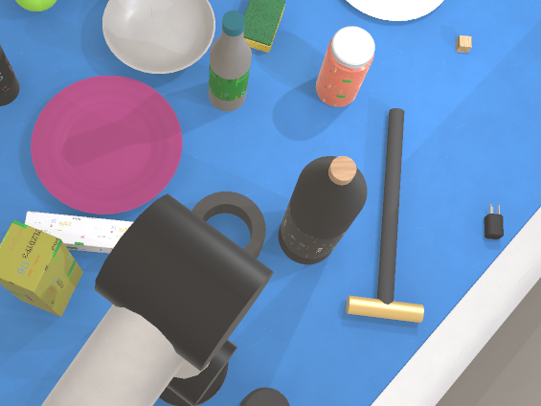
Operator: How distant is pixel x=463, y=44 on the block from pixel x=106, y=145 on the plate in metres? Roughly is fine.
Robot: 0.61
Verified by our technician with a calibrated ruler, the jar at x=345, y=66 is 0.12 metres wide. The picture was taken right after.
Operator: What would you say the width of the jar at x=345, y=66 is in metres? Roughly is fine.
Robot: 0.12
